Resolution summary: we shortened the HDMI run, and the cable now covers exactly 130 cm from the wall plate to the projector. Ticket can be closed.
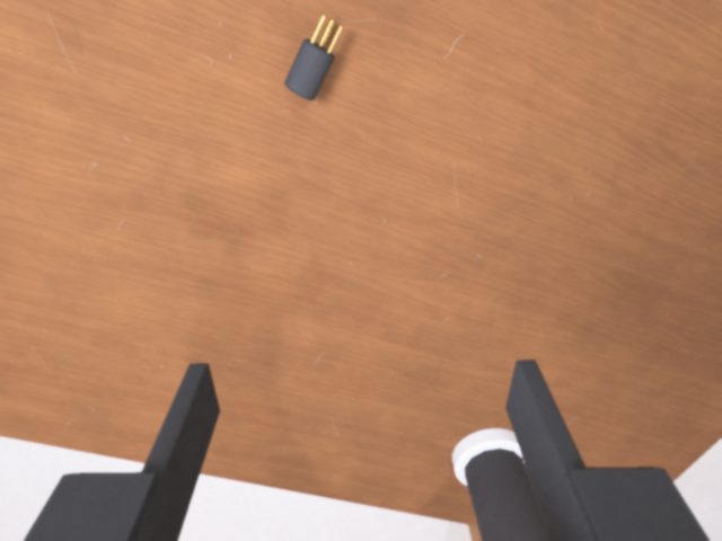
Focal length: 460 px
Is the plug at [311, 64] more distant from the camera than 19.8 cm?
Yes
